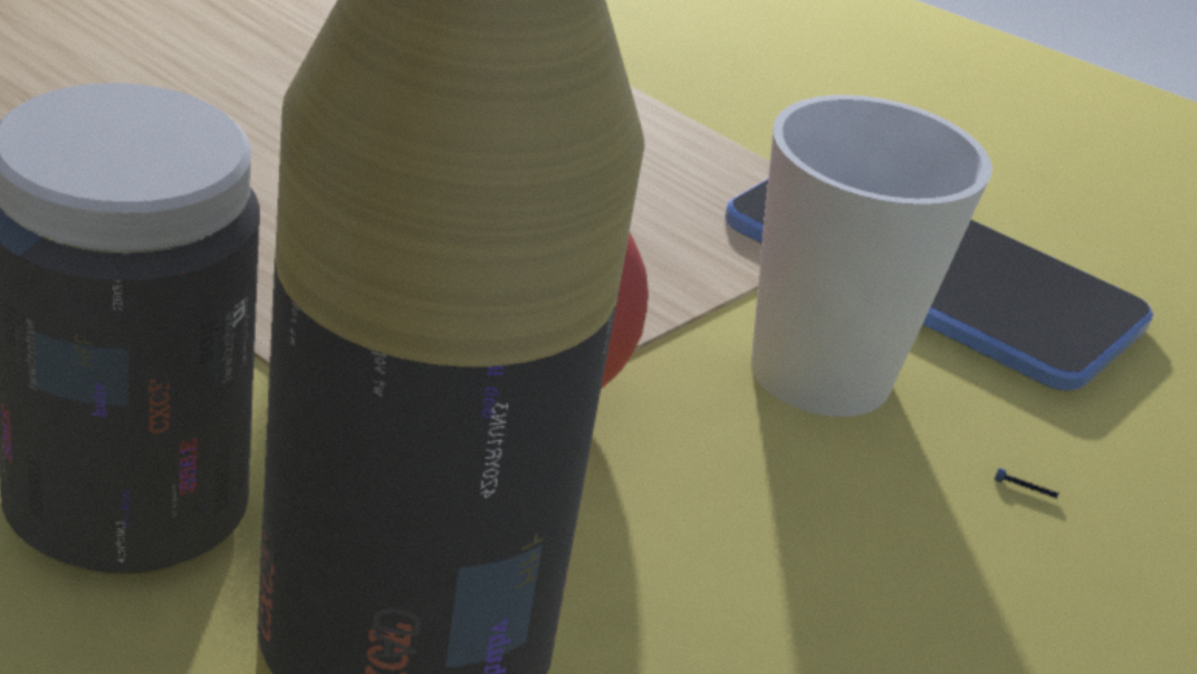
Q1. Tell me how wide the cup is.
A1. 6 centimeters

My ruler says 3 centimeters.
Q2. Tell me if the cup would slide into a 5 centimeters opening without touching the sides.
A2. Yes

